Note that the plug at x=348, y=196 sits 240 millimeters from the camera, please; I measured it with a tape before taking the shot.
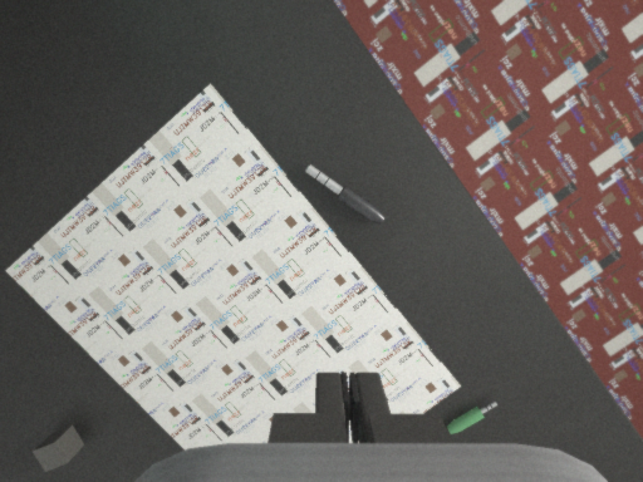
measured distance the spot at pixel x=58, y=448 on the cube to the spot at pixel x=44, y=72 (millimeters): 274
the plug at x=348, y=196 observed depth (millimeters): 240
